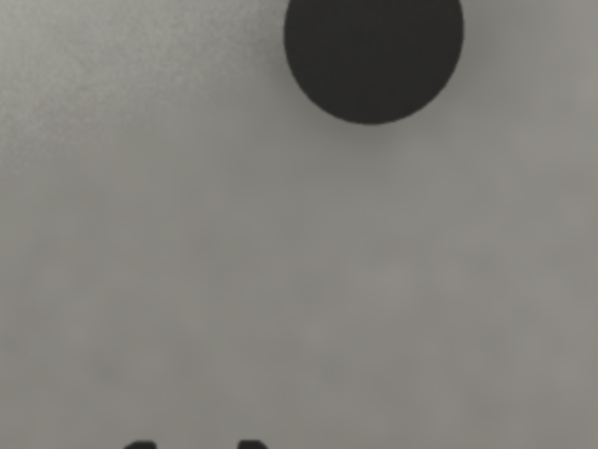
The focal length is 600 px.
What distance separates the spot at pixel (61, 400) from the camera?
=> Maybe 22.7 cm.
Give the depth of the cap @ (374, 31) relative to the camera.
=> Estimated at 15.9 cm.
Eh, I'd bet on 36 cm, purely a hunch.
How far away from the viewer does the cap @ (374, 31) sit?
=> Estimated at 15.9 cm.
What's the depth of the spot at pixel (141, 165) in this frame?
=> Somewhere near 19.8 cm.
